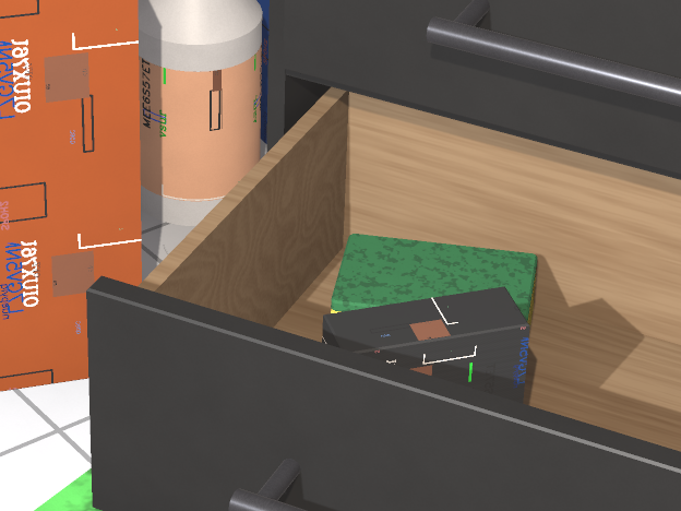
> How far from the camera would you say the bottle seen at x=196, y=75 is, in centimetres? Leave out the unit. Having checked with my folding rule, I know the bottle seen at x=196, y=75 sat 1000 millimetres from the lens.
100
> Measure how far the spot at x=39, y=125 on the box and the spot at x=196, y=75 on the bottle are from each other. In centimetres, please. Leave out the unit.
12.7
